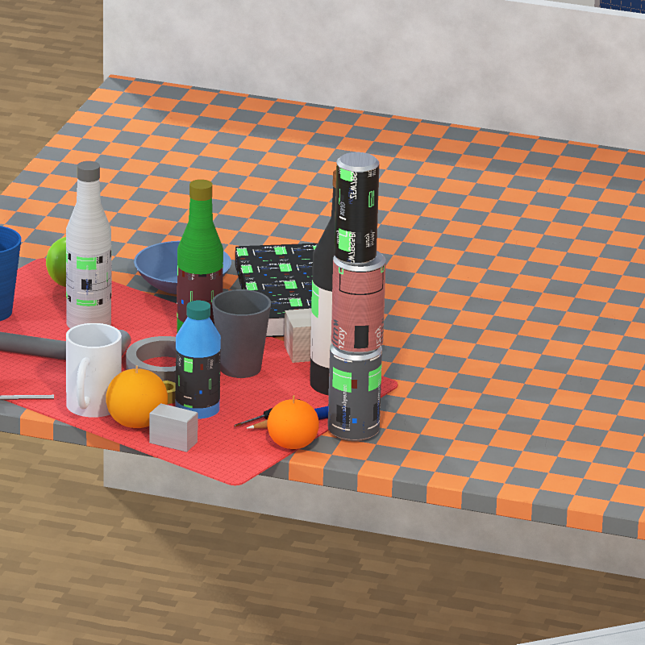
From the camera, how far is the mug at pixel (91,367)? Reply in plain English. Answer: Looks like 5.33 metres.
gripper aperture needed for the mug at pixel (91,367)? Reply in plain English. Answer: Roughly 0.07 metres.
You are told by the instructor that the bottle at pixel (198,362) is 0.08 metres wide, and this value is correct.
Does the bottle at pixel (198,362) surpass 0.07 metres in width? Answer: Yes.
